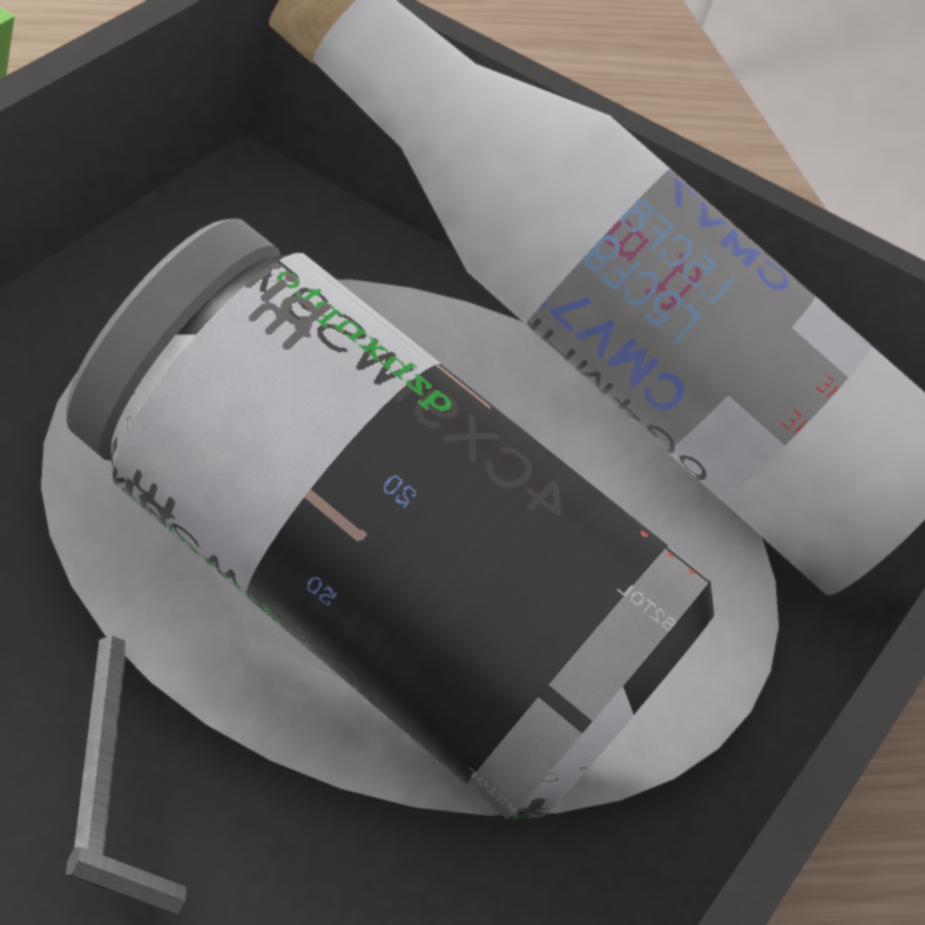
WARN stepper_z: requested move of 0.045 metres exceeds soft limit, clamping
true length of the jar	0.15 metres
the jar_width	0.072 metres
